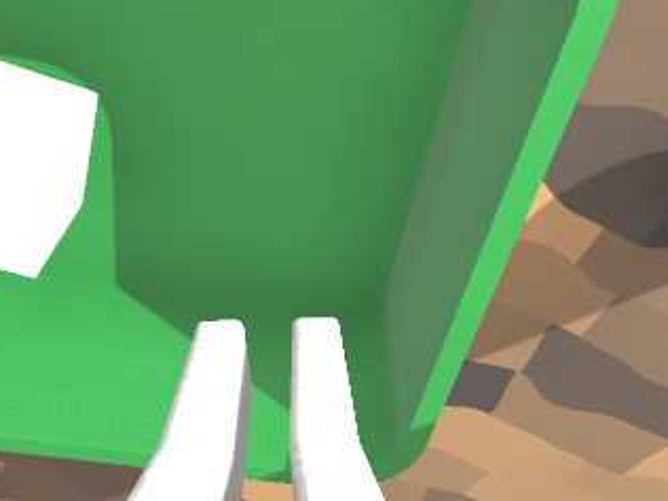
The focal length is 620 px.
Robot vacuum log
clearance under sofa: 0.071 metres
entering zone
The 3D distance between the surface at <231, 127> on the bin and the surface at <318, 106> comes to 0.03 metres.
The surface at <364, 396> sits 0.22 metres from the camera.
